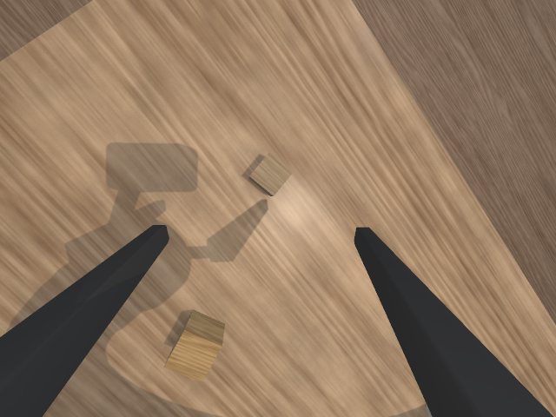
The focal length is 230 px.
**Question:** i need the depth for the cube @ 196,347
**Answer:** Around 207 mm.

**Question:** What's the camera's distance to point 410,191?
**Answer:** It's roughly 271 mm from the lens.

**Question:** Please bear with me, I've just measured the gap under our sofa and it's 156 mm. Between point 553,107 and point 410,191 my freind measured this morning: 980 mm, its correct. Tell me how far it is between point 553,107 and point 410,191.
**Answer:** It's 980 mm, as stated.

